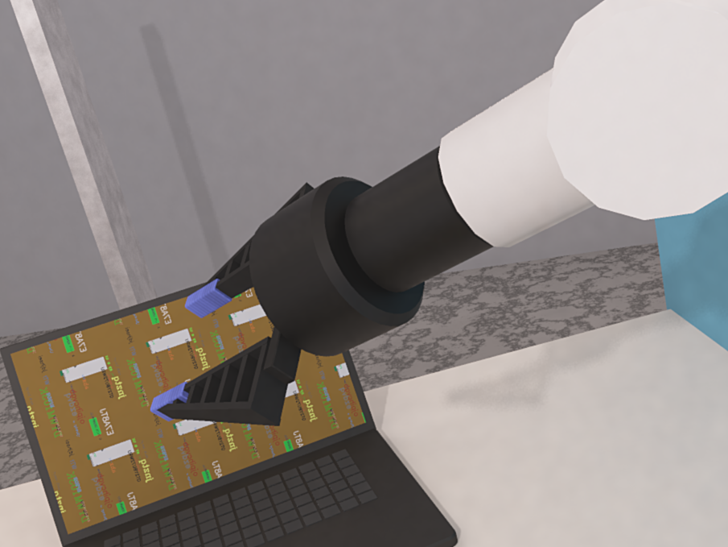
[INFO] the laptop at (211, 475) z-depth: 91.6 centimeters
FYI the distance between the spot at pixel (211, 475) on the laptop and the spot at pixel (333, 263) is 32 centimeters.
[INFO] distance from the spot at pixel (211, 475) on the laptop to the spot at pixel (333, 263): 32 centimeters
